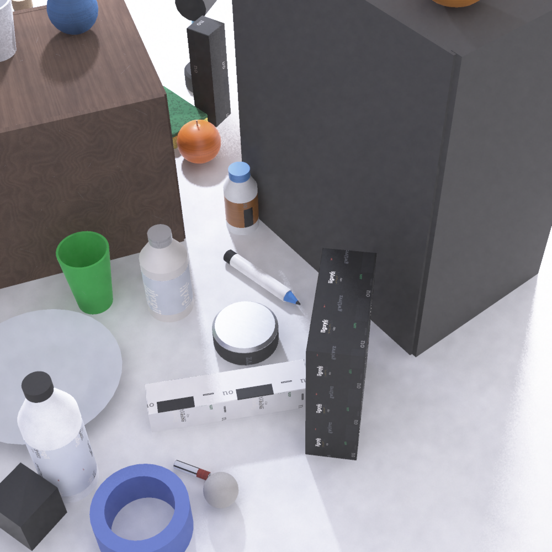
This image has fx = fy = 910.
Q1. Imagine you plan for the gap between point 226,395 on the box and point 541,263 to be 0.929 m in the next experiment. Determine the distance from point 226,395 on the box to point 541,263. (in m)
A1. 0.495 m.

